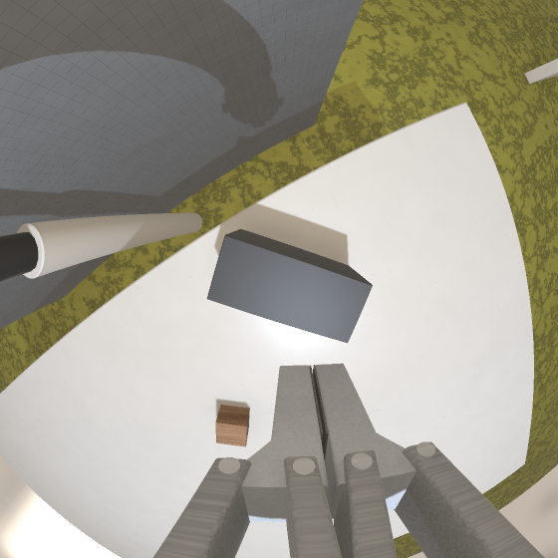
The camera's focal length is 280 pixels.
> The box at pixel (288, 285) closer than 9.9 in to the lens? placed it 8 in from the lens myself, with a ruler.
yes
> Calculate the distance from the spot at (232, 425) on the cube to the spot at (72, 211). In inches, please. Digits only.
20.1
